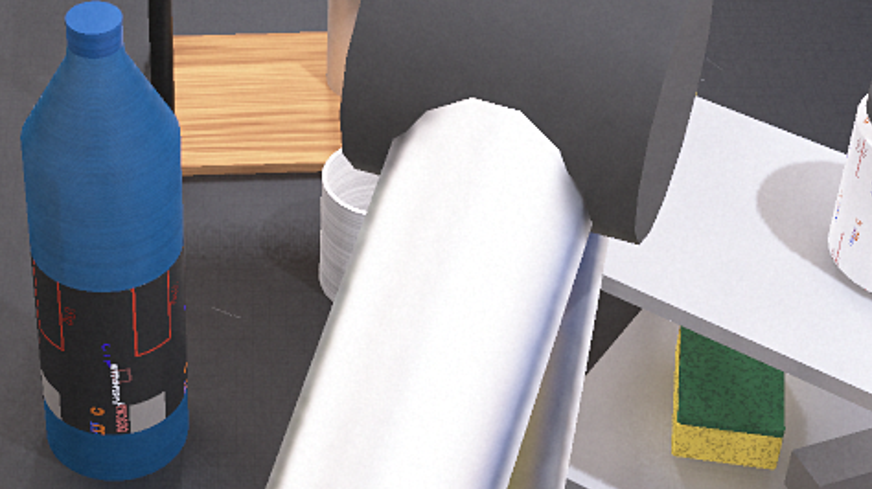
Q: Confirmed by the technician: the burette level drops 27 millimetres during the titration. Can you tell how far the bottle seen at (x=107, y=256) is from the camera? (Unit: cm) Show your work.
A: Actual size ~ 8.5 cm
Edges: (29, 246), (182, 236)
Size in the image = sqrt((182 - 29)**2 + (246 - 236)**2) = 153 px
Focal length ~ 2090 px
Distance from the camera = focal length * actual size / size in the image = 2090 * 8.5 / 153 = 116.1 cm
